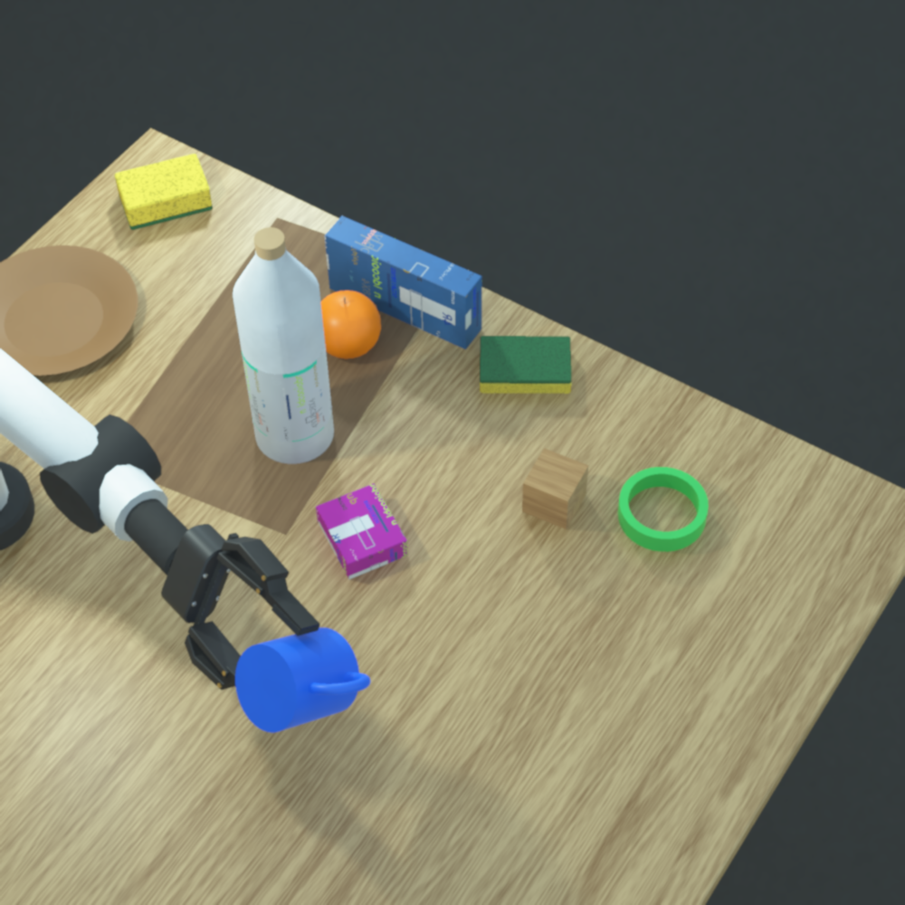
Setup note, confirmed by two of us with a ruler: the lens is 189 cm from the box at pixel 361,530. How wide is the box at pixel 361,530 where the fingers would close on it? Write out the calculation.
Depth = 189.0 cm (given)
Opposite edges: (331, 546), (392, 515)
Apparent size = √((392 - 331)² + (546 - 515)²) = 68 px
Focal length ≈ 1800 px
Actual size = depth · apparent size / focal length = 189.0 · 68 / 1800 = 7.1 cm
